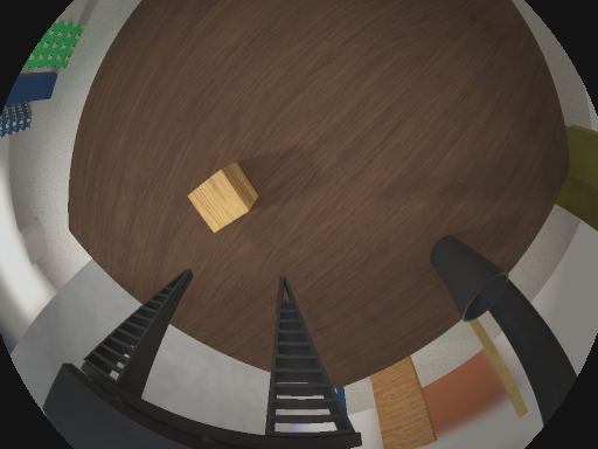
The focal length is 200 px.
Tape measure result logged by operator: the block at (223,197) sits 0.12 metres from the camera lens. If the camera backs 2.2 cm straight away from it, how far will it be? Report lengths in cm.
14.2 cm
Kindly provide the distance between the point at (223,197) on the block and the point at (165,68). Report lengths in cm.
13.2 cm
